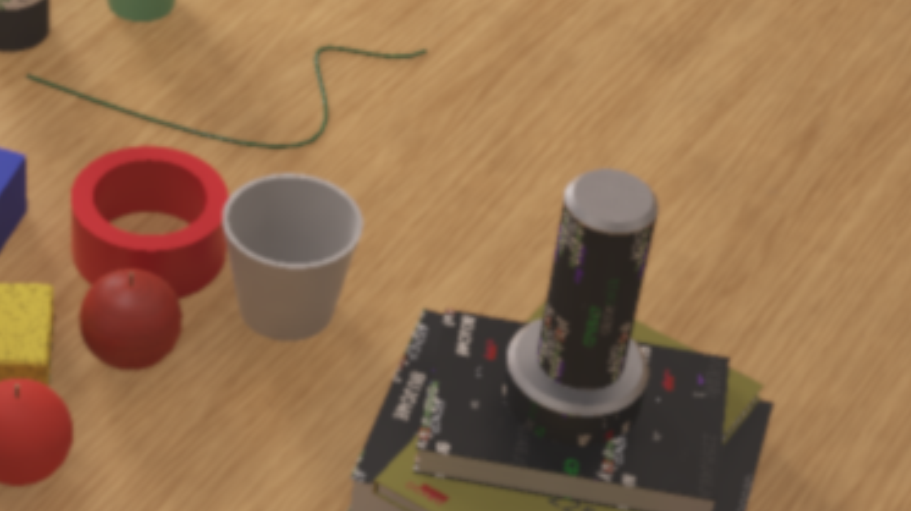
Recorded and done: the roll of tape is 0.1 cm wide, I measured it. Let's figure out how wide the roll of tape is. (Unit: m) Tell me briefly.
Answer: I think there's been a mix-up: it looks like 0.1m, not 0.1 cm.
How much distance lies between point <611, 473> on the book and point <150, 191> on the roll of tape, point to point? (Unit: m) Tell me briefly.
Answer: That's roughly 0.41m.
